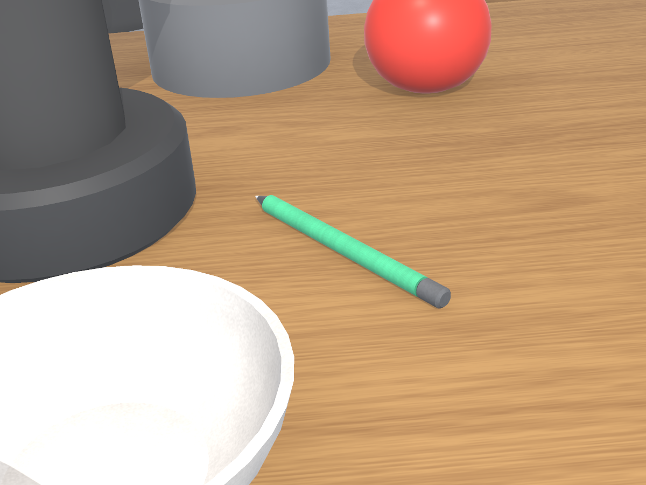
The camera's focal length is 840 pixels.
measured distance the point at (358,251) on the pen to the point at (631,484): 0.119 m
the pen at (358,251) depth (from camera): 0.285 m
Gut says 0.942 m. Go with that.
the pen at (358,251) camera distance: 0.285 m
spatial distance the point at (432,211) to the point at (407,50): 0.106 m
